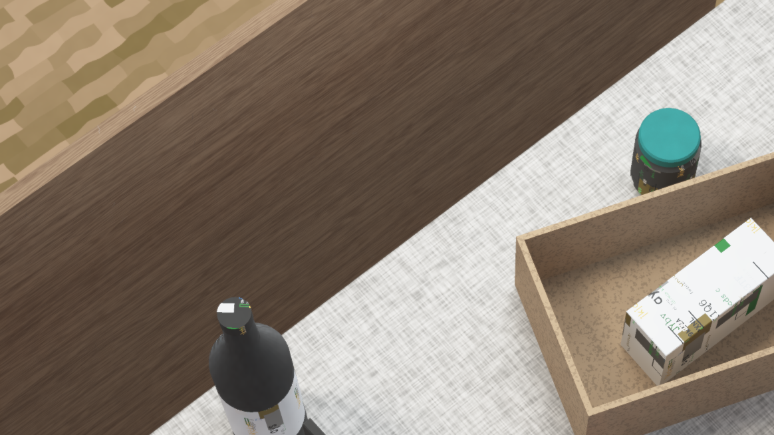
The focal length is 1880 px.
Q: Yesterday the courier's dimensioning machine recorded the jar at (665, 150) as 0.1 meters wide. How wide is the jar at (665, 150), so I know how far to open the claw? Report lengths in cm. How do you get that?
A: Real size = 10.0 cm, as given
So the width is 10.0 cm.
